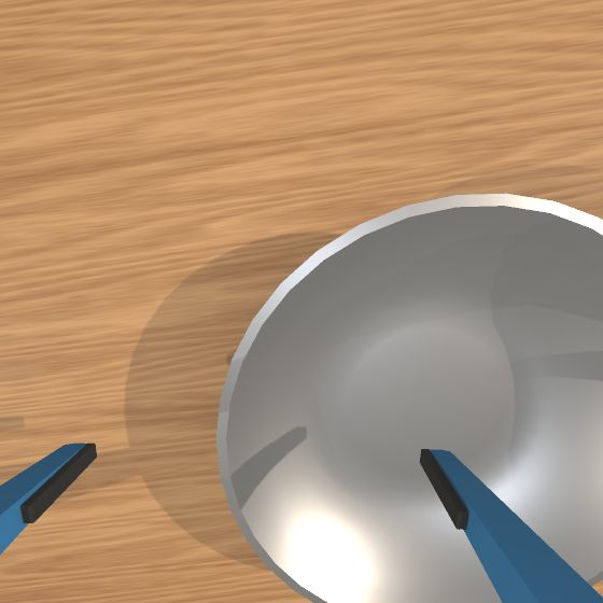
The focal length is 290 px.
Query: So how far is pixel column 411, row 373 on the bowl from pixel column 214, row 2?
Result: approximately 5.5 inches
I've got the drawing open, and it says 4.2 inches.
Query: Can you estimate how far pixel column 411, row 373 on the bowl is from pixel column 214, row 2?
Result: 4.2 inches
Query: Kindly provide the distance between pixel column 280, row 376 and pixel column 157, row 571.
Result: approximately 3.5 inches
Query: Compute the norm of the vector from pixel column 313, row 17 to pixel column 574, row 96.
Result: approximately 2.7 inches
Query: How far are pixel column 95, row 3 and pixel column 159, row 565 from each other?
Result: approximately 6.5 inches
